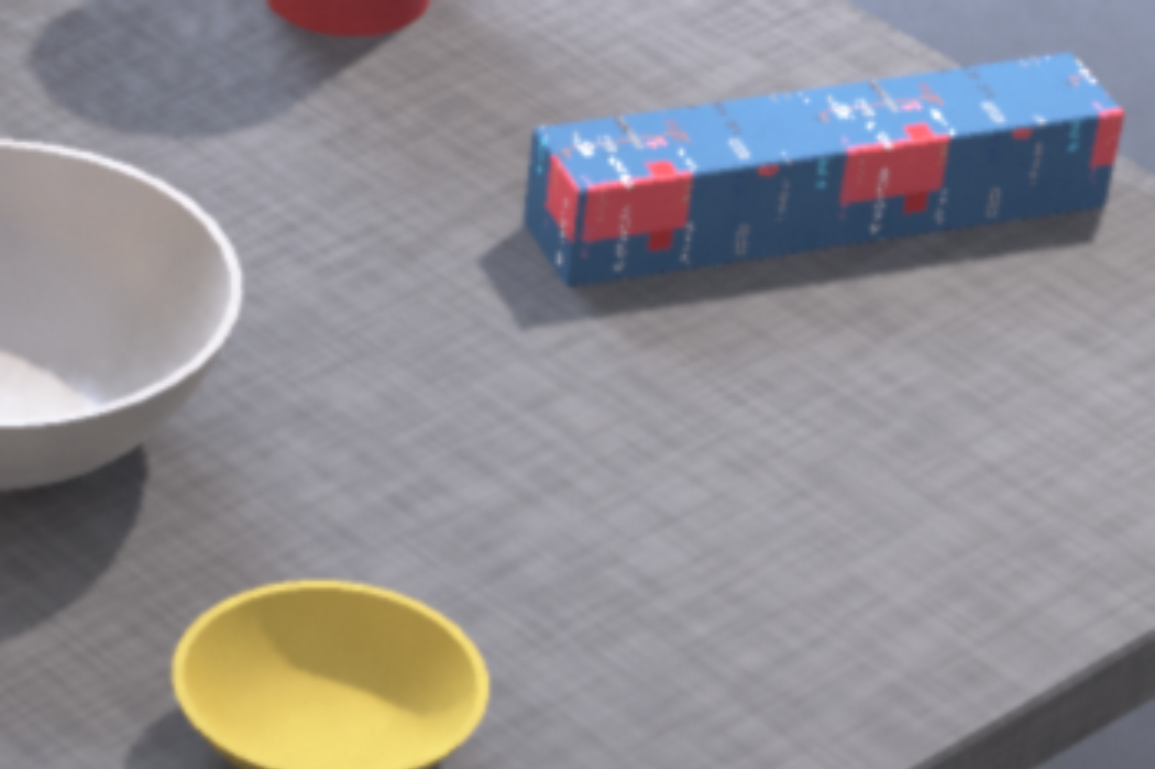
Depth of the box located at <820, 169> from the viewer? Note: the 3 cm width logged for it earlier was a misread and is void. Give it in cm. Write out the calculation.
Real span ≈ 5.1 cm
Endpoints: (812, 92), (834, 245)
Apparent span = √((834 − 812)² + (245 − 92)²) = 155 px
Focal length ≈ 4570 px
Distance = focal length × real span / apparent span = 4570 × 5.1 / 155 = 150.4 cm
